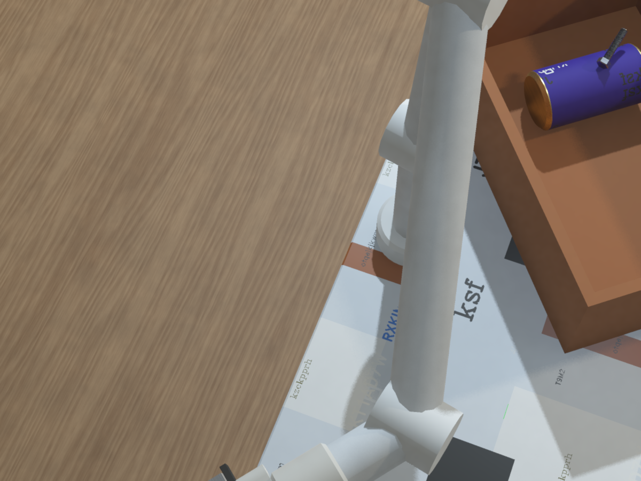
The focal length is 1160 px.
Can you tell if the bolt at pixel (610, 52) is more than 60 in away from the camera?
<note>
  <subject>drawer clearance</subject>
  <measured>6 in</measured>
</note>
no
